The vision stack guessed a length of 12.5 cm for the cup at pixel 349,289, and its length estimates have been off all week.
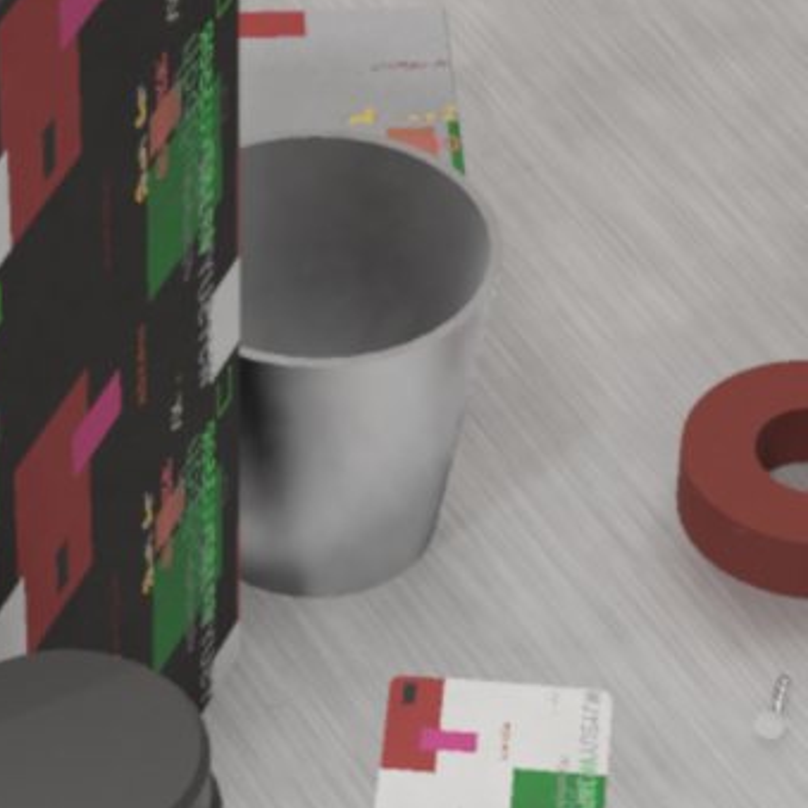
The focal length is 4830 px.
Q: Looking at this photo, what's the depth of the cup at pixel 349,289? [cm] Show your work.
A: Physical size ≈ 11.3 cm
Endpoints: (370, 134), (370, 587)
Size in the image = 587 - 134 = 453 px
Distance from the camera = focal length × physical size / size in the image = 4830 × 11.3 / 453 = 120.5 cm
